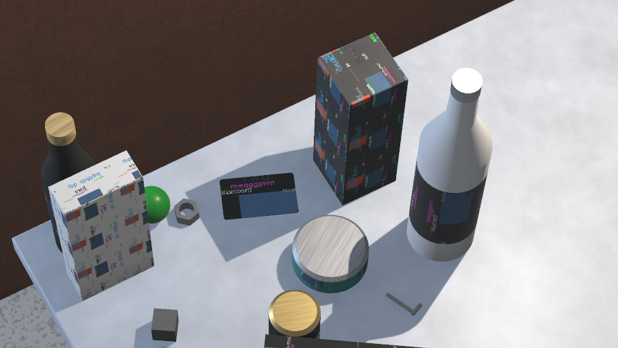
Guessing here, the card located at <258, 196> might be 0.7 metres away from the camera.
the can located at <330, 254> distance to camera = 1.8 metres.
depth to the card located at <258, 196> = 1.9 metres.
